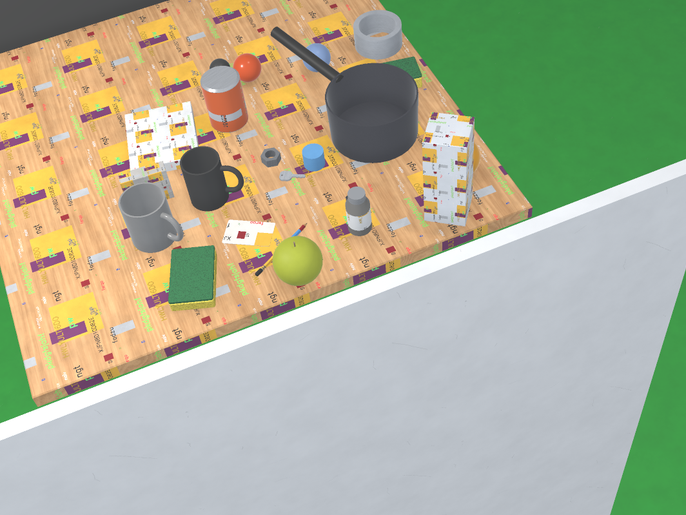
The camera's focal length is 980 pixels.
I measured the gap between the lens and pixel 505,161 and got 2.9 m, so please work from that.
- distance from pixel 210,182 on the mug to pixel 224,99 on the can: 0.19 m
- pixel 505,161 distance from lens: 2.9 m
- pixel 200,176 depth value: 1.68 m
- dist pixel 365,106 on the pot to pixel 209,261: 0.46 m
